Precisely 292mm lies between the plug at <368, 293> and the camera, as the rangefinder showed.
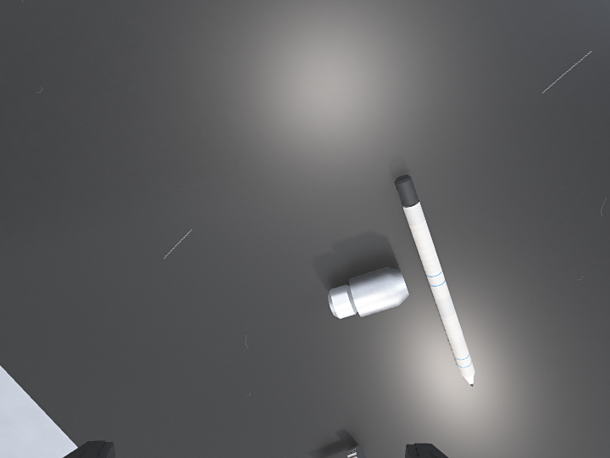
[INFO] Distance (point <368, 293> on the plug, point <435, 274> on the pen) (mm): 48
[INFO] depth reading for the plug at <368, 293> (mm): 292
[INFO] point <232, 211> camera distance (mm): 297
